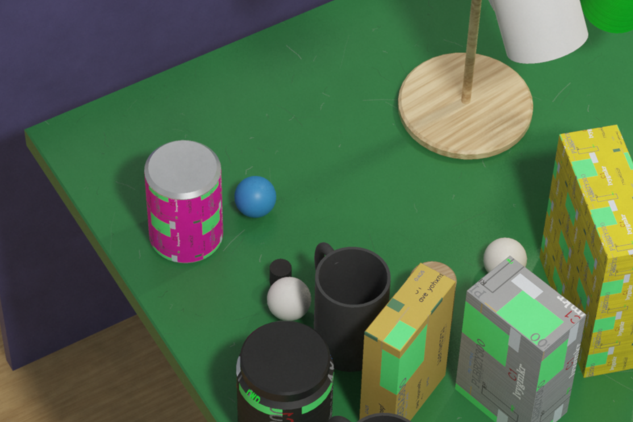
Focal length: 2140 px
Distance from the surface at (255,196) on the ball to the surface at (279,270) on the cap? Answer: 9 cm
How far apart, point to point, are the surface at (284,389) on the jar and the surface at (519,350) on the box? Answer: 21 cm
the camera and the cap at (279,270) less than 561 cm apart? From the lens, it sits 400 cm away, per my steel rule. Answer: yes
